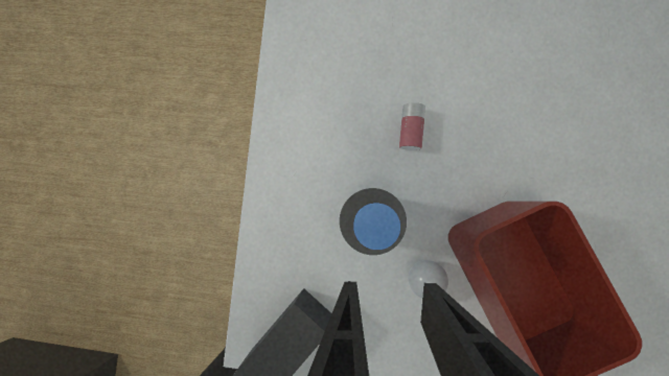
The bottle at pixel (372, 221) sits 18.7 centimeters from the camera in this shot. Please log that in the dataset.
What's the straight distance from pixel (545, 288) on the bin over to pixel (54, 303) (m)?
Measured in 3D, the distance from pixel (545, 288) on the bin to pixel (54, 303) is 1.713 m.

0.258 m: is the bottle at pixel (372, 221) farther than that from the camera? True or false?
False

